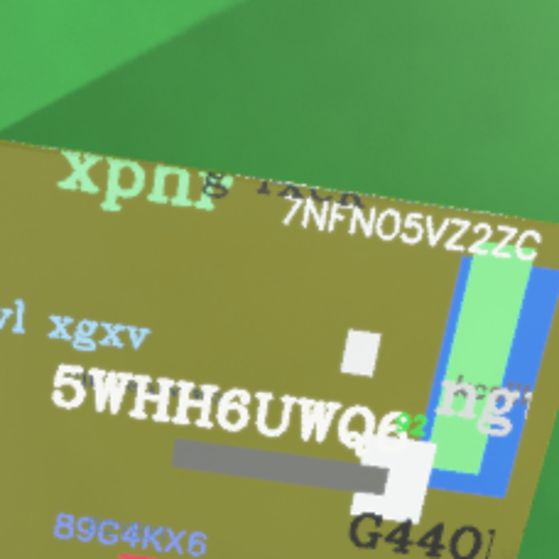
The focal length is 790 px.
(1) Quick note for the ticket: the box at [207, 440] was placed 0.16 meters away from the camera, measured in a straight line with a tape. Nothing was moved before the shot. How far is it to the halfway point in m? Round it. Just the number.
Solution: 0.08
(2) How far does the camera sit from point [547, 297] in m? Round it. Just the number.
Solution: 0.16
